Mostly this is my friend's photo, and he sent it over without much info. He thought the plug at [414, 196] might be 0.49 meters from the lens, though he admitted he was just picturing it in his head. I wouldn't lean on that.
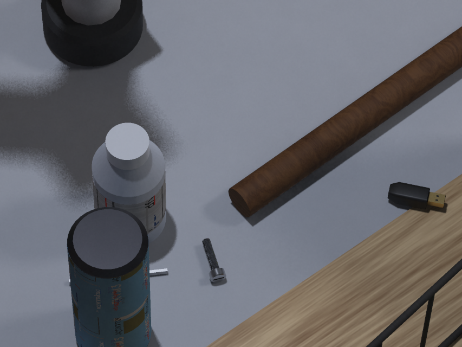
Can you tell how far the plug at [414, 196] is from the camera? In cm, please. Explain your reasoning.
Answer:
True size ≈ 4.0 cm
Edge pixels: (389, 191), (444, 202)
Size in the image = √((444 − 389)² + (202 − 191)²) = 56 px
Focal length ≈ 2320 px
Depth = focal length × true size ÷ size in the image = 2320 × 4.0 ÷ 56 = 165.7 cm
